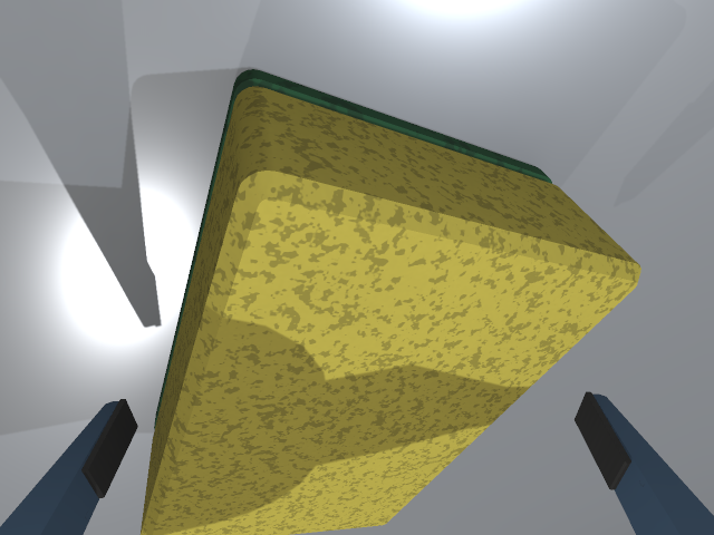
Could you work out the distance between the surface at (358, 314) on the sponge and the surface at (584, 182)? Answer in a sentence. That's roughly 6.7 cm.
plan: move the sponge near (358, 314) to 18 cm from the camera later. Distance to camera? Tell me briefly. Roughly 5.8 cm from the viewpoint.
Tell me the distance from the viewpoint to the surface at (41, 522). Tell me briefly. Around 6.7 cm.
